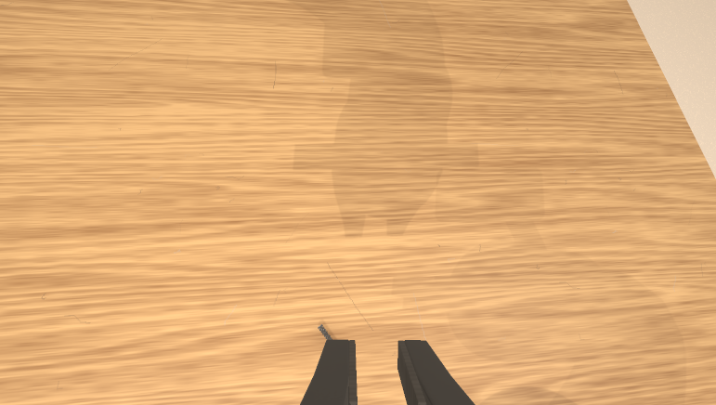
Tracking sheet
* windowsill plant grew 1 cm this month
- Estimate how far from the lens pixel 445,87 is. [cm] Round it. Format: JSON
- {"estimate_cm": 30}
